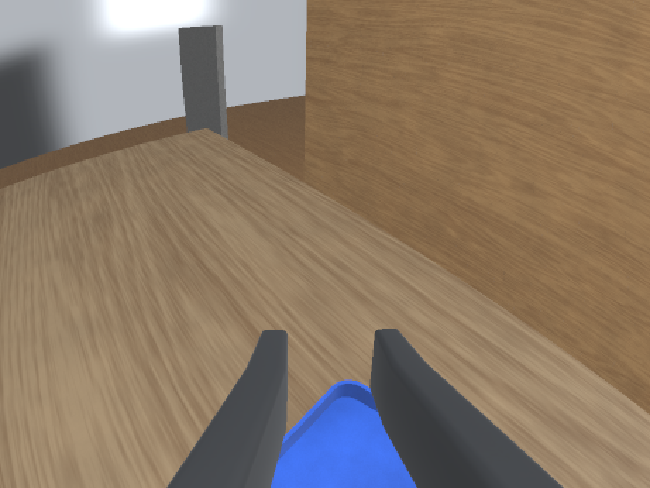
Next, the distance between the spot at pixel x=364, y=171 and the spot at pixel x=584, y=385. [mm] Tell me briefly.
Around 659 millimetres, point to point.
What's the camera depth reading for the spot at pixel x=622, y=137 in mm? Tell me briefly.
Somewhere near 393 millimetres.
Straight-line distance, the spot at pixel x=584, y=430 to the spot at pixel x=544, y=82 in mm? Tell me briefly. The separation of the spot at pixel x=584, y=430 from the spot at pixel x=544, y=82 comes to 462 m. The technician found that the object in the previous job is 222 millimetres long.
Roughly 462 millimetres. The 462 m figure must have the wrong number or unit.
